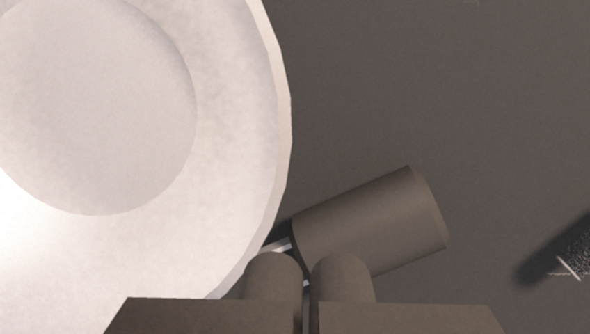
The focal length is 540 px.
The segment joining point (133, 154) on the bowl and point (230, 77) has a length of 4 centimetres.
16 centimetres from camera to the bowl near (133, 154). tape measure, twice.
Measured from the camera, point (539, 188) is 16 centimetres away.
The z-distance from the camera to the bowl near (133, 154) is 16 centimetres.
